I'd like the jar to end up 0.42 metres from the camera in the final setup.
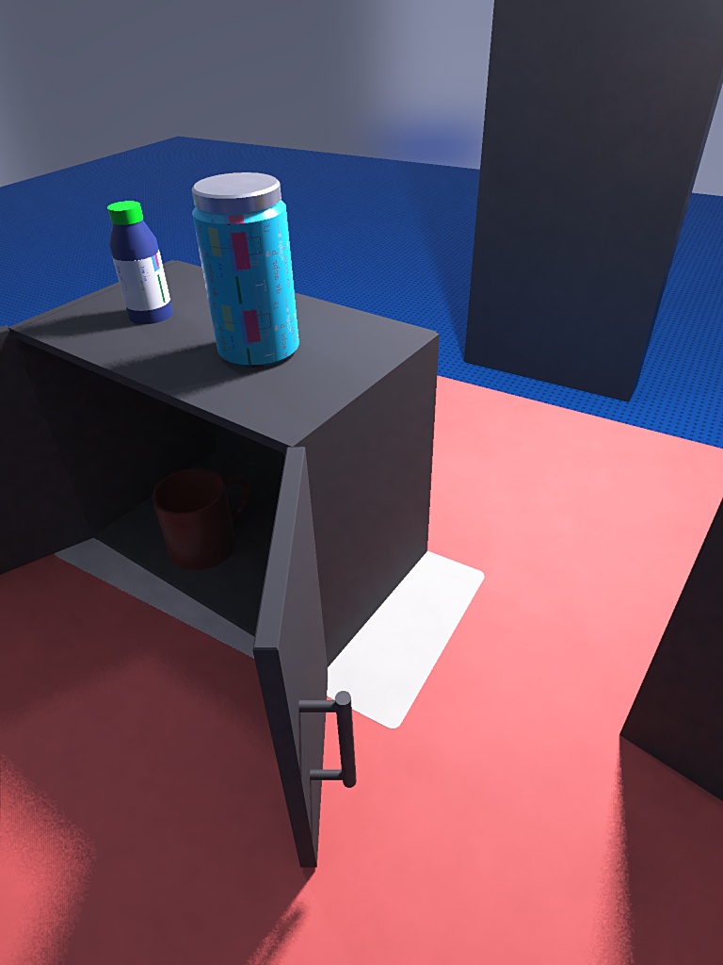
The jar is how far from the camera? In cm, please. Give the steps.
True size ≈ 7.3 cm
Endpoints: (204, 277), (289, 262)
Apparent size = √((289 − 204)² + (277 − 262)²) = 86 px
Focal length ≈ 640 px
Depth = focal length × true size / apparent size = 640 × 7.3 / 86 = 54.3 cm
